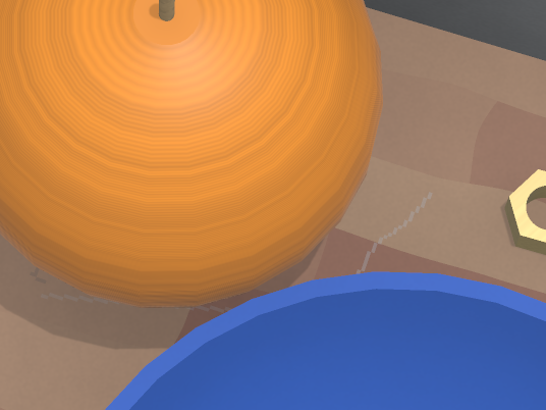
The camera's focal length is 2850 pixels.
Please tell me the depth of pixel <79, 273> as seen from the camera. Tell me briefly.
About 18.3in from the camera.
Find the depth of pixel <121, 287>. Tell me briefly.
It's about 18.3in away.
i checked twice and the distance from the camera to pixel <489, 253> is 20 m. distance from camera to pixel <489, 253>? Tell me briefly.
It looks closer to 20.1in, so I'd double-check that 20 m.
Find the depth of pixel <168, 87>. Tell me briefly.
The camera is 17.6in from pixel <168, 87>.
